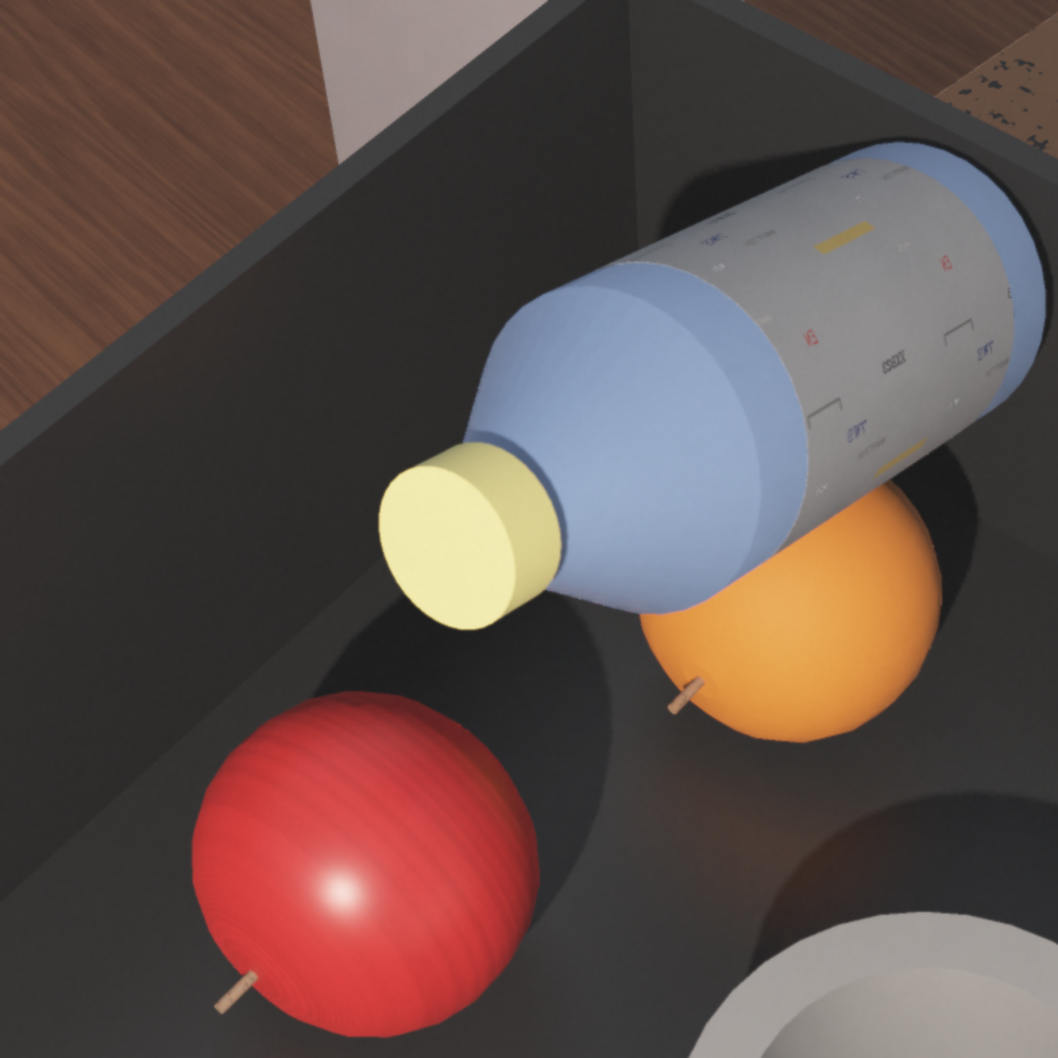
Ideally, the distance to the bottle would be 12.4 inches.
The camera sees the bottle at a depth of 16.8 inches.
